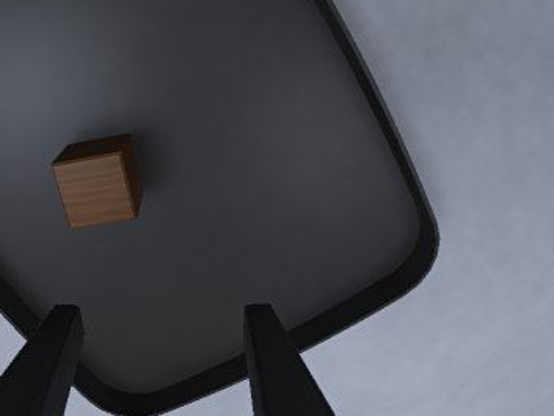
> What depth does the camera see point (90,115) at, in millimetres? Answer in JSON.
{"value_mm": 177}
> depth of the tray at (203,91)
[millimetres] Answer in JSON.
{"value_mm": 182}
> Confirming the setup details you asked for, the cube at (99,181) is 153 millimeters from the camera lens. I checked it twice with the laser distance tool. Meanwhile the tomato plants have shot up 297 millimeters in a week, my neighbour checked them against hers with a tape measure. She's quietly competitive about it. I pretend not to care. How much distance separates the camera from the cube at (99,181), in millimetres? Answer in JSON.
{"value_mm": 153}
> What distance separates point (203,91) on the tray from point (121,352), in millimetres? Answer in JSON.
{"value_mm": 137}
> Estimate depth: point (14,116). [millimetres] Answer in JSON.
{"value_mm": 162}
